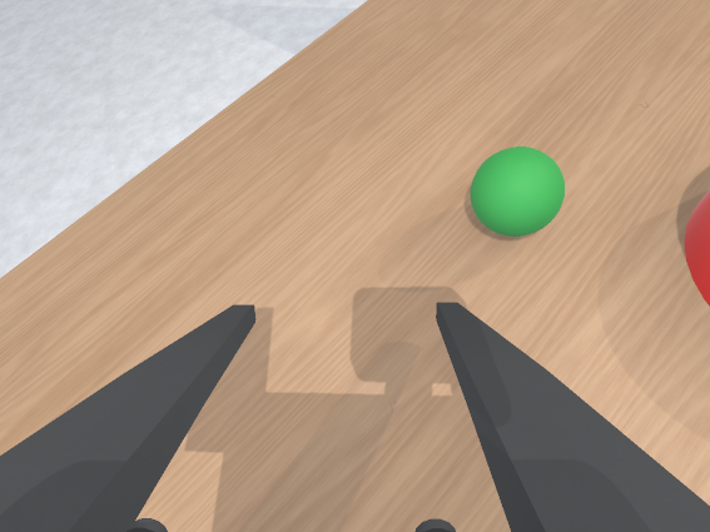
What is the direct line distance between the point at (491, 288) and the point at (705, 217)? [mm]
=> ~77 mm
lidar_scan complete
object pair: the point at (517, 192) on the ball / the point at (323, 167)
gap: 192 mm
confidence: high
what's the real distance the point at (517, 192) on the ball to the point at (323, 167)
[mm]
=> 192 mm
